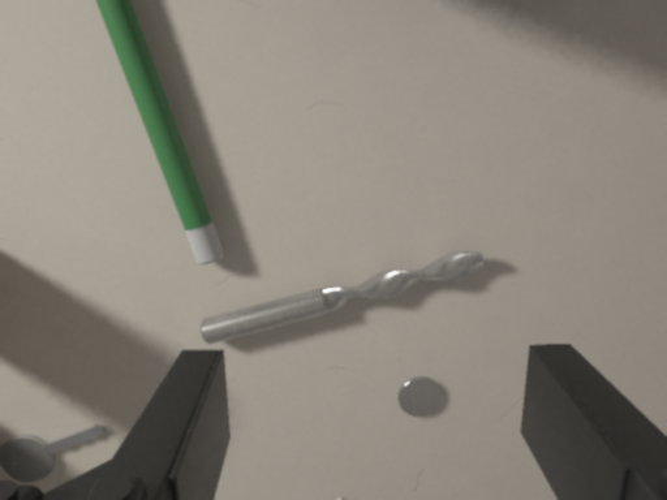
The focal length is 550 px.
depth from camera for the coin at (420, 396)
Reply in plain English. The coin at (420, 396) is at a depth of 23.9 cm.
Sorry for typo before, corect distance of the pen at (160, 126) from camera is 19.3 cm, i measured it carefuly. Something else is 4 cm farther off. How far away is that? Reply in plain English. That would be 23.3 cm.
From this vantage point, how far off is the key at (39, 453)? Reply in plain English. The camera sees the key at (39, 453) at a depth of 24.5 cm.
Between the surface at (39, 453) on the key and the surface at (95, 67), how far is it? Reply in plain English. Measured point to point, the surface at (39, 453) on the key and the surface at (95, 67) are 16.9 cm apart.
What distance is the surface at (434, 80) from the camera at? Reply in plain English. The surface at (434, 80) has a depth from the camera of 19.9 cm.
